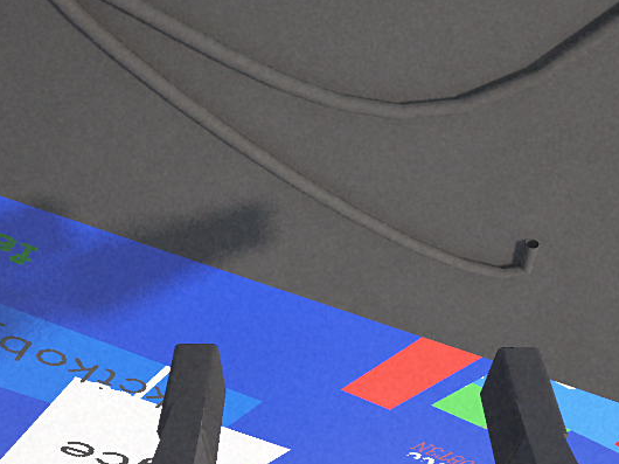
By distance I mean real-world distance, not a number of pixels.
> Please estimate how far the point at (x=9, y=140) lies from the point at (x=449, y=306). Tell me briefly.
They're about 0.175 metres apart.
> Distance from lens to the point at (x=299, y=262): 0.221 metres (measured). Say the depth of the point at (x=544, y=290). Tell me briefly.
It's 0.232 metres away.
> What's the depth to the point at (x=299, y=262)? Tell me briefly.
0.221 metres from the camera.
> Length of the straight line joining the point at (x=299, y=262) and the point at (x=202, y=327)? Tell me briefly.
0.061 metres
